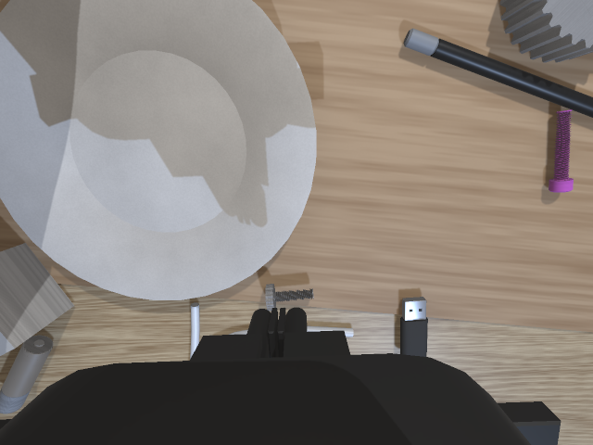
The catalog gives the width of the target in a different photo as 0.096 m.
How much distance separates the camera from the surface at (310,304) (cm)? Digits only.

17.5

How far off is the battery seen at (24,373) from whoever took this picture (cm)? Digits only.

17.4

